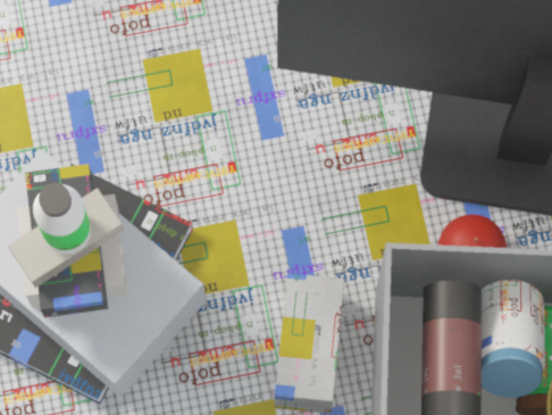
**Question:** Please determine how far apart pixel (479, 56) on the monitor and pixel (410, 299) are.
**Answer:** approx 0.33 m

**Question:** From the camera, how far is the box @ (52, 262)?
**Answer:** The box @ (52, 262) sits about 2.01 m away.

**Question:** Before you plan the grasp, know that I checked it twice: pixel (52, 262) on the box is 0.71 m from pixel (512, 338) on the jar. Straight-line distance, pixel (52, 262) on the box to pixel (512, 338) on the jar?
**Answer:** I get 0.71 m.

